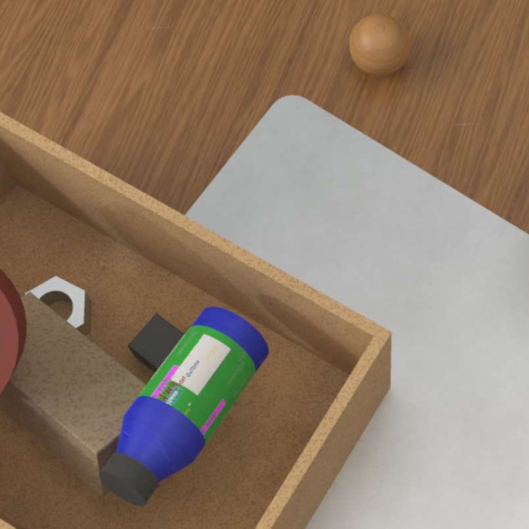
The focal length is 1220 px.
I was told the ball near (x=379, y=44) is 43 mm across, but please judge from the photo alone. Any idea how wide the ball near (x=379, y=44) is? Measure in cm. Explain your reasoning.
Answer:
Distance from the camera ≈ 84.1 cm
Edge pixels: (358, 23), (401, 65)
Apparent size = √((401 - 358)² + (65 - 23)²) = 60 px
Physical size = distance from the camera · apparent size / focal length = 84.1 · 60 / 1220 = 4.1 cm
